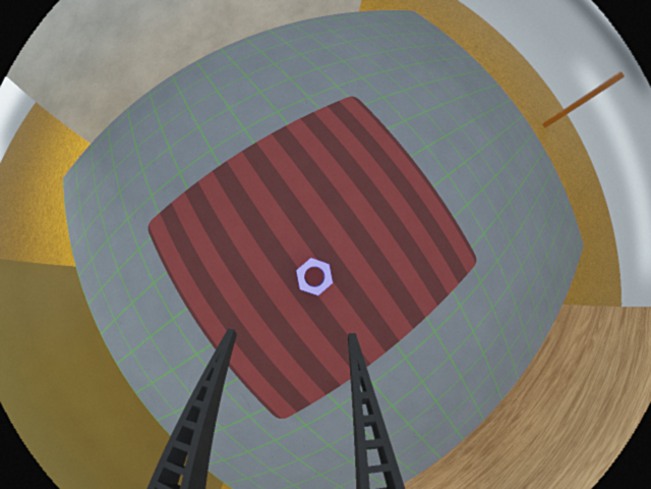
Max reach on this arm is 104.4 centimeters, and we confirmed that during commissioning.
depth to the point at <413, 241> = 20 centimeters
